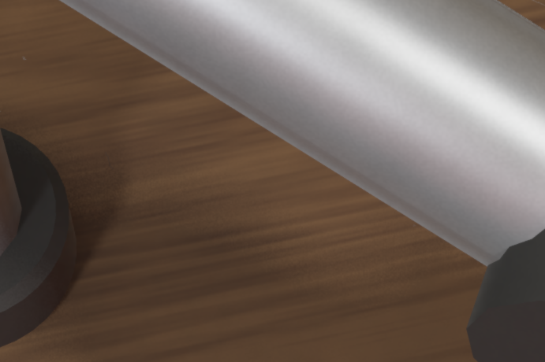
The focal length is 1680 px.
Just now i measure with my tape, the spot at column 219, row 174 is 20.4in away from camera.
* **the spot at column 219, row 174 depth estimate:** 20.4in
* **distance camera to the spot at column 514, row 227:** 10.2in
